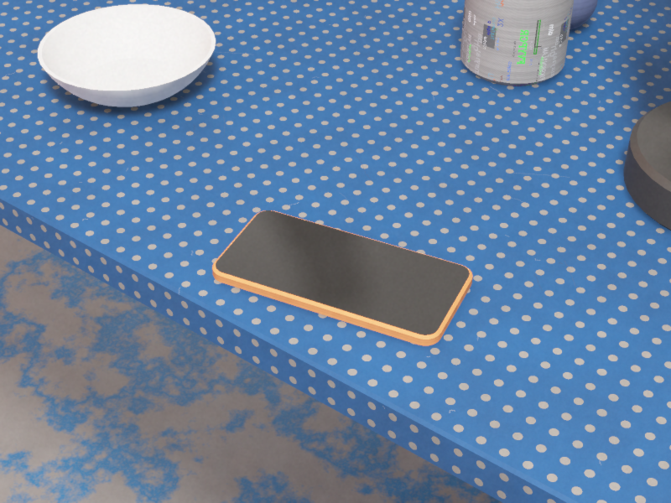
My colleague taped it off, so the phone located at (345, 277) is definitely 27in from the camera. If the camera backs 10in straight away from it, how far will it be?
That would be 37in.
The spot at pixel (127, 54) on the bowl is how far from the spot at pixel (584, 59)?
In the real scene, the spot at pixel (127, 54) on the bowl and the spot at pixel (584, 59) are separated by 14.3in, point to point.
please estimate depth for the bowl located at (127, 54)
The camera is separated from the bowl located at (127, 54) by 35.4in.
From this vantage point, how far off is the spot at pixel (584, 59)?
The camera is separated from the spot at pixel (584, 59) by 35.7in.
